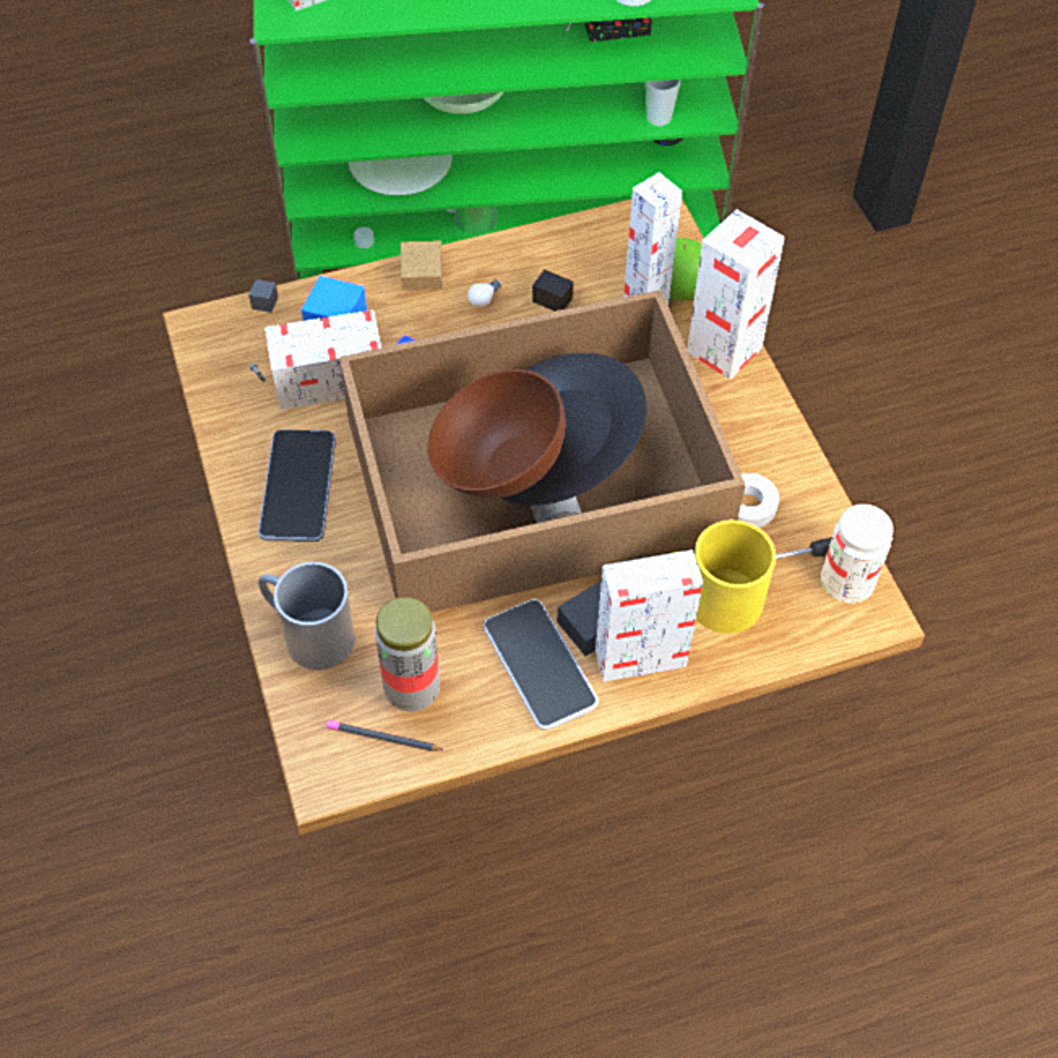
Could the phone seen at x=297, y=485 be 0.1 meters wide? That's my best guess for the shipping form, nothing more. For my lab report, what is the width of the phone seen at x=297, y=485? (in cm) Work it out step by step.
Distance ≈ 184.1 cm
Edge pixels: (266, 481), (329, 489)
Size in the image = sqrt((329 - 266)^2 + (489 - 481)^2) = 64 px
Focal length ≈ 1530 px
Physical size = distance * size in the image / focal length = 184.1 * 64 / 1530 = 7.7 cm
